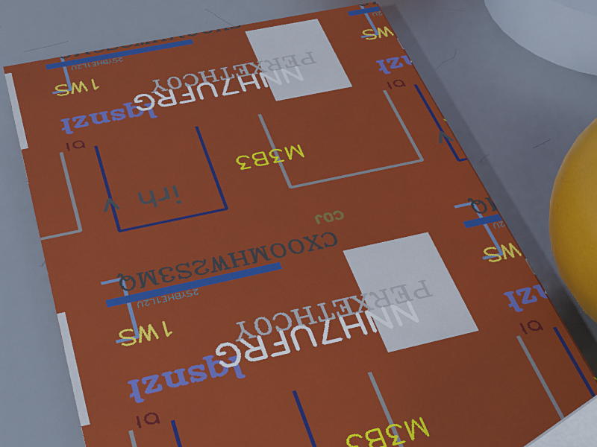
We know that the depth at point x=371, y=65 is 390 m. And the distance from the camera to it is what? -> 390 m can't be right. It looks like about 390 millimetres.
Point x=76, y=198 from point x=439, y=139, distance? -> 110 millimetres.
